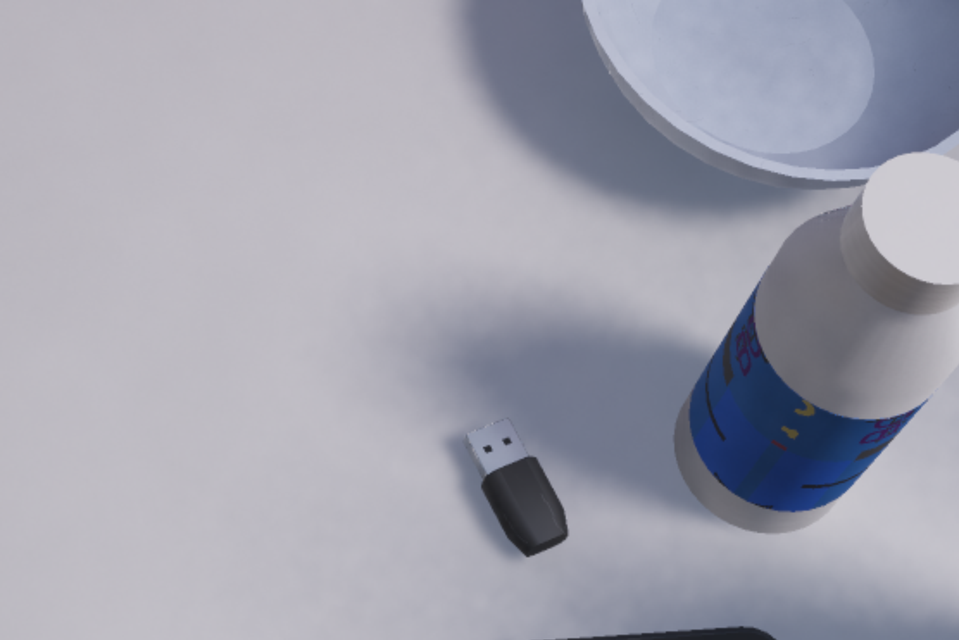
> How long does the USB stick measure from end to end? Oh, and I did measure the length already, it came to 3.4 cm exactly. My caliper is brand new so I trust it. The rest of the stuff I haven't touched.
3.4 cm.
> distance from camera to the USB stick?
Approx. 47.8 cm.
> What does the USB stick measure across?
Approx. 1.5 cm.
